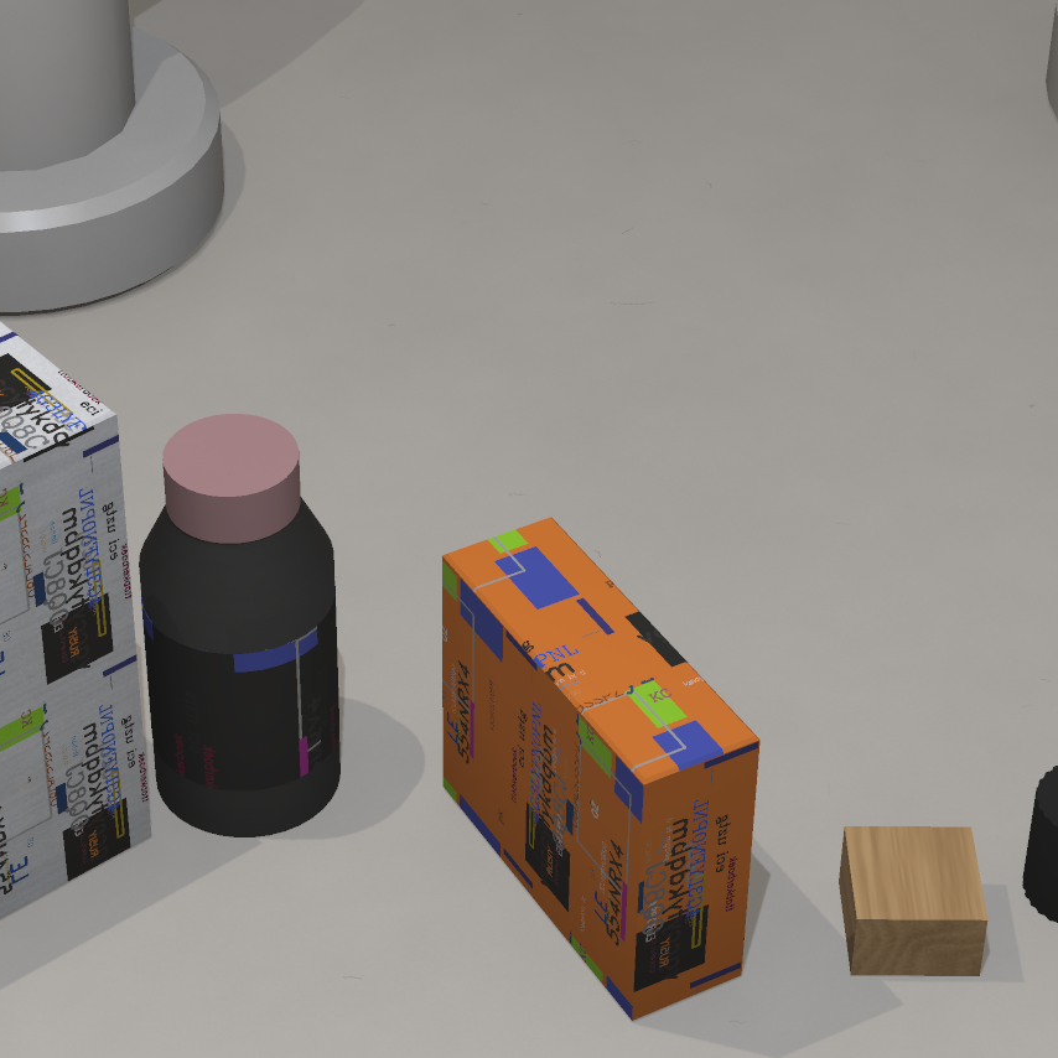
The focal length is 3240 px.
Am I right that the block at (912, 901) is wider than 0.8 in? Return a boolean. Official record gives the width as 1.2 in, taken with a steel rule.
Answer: True.
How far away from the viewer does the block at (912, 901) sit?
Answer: Around 27.7 in.
